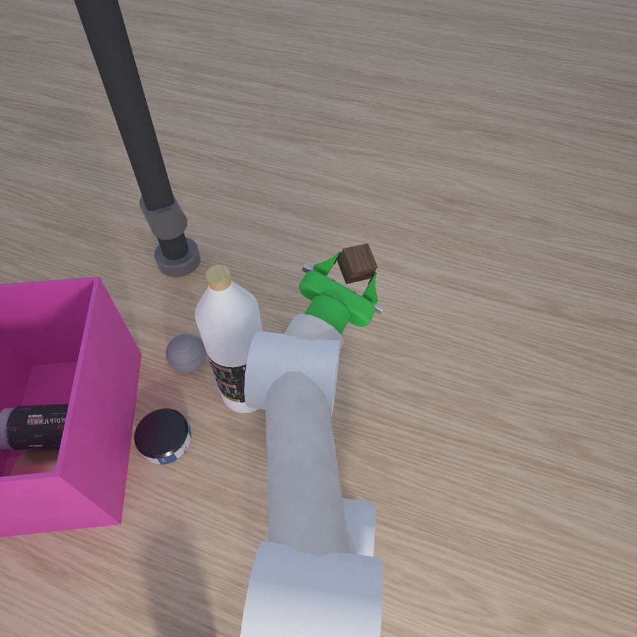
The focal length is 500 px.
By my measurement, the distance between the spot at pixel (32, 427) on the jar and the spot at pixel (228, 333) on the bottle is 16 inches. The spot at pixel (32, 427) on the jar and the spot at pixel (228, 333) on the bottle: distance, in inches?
16 inches
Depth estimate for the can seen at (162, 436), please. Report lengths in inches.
37.2 inches
